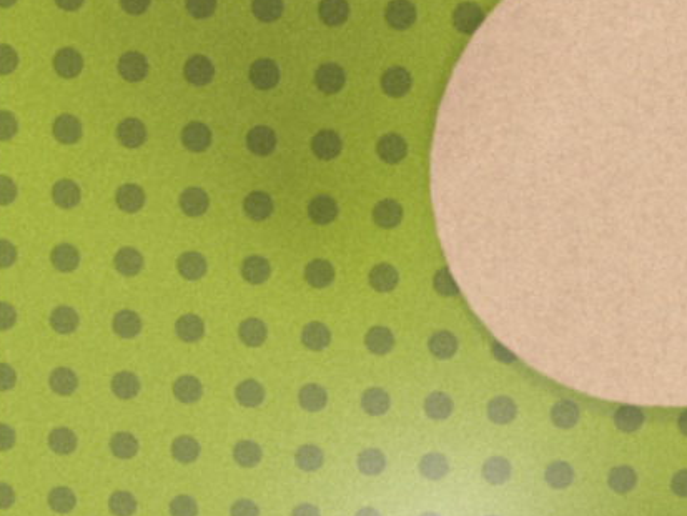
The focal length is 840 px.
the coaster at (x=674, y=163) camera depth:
18 centimetres
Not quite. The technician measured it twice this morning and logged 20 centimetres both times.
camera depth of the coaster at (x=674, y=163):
20 centimetres
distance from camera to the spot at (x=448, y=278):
21 centimetres
